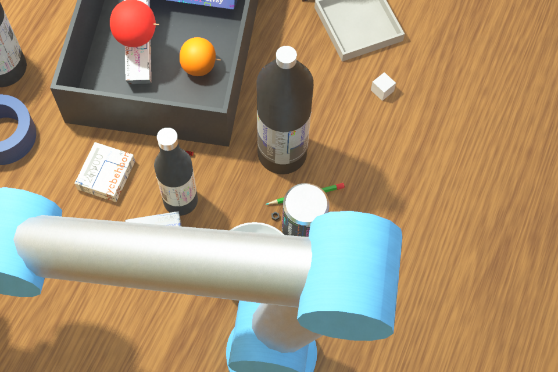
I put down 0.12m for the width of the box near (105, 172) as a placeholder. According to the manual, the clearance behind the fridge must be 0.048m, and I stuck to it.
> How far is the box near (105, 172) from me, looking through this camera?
1.5m
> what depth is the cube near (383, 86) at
1.58m
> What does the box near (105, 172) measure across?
0.08m
